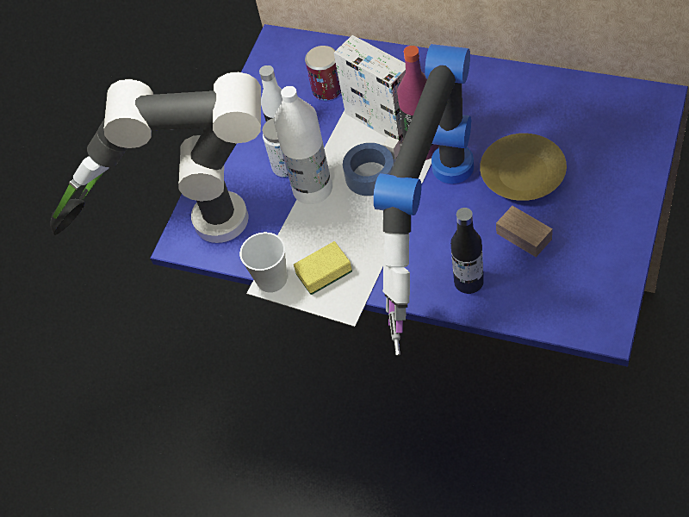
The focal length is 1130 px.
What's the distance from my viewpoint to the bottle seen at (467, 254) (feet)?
I'd estimate 7.1 feet.

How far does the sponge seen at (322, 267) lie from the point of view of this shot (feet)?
The sponge seen at (322, 267) sits about 7.6 feet away.

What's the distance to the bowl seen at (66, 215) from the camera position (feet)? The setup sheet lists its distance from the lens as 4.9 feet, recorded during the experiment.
The depth is 4.9 feet.

